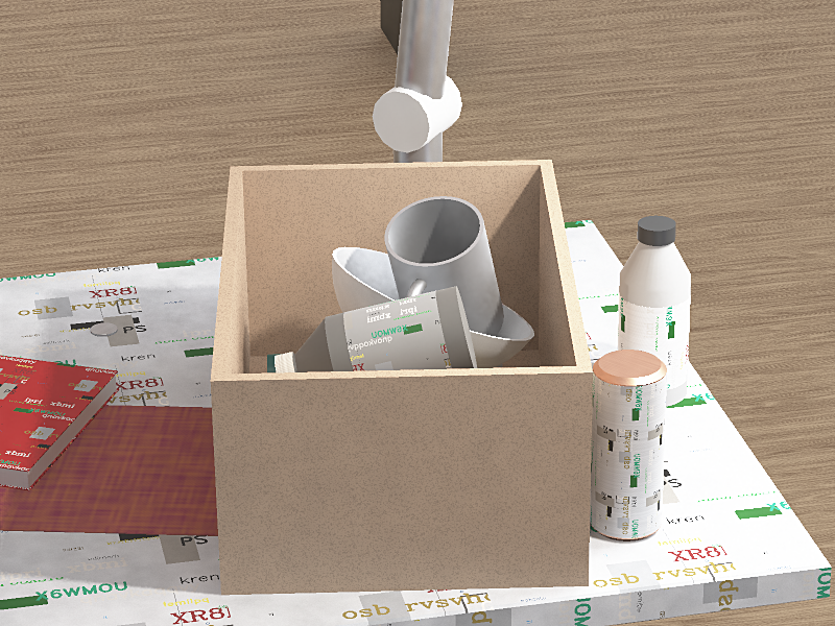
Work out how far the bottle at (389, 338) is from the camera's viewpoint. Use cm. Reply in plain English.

That's 189 centimeters.

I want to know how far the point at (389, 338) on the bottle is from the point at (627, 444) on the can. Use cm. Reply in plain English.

roughly 19 centimeters

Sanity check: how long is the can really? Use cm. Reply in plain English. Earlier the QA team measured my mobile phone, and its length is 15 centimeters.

About 14 centimeters, I think.

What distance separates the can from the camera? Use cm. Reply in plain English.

Close to 190 centimeters.

